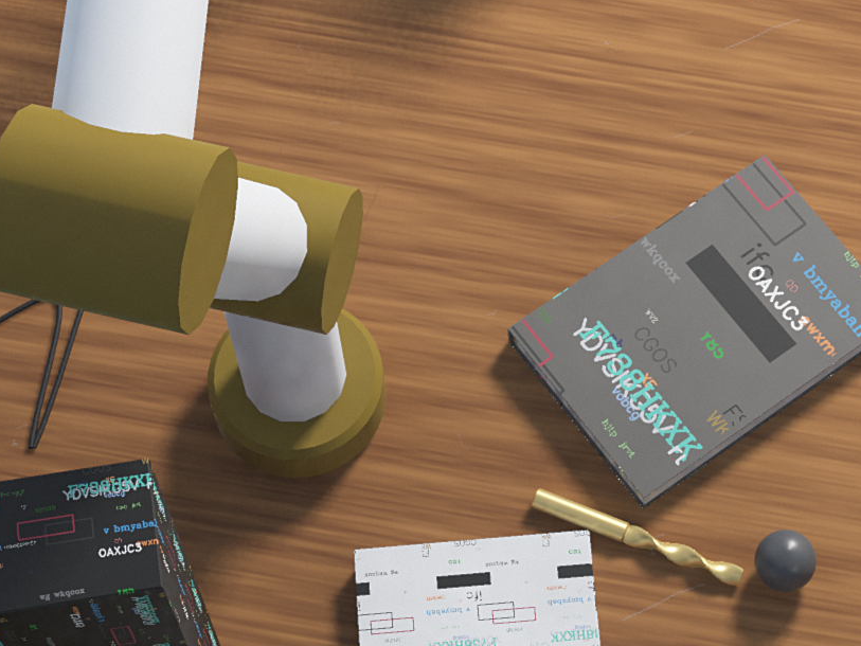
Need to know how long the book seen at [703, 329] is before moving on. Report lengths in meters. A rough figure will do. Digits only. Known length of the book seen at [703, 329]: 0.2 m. 0.2
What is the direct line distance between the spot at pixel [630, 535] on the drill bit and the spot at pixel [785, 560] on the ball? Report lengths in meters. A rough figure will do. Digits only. 0.1
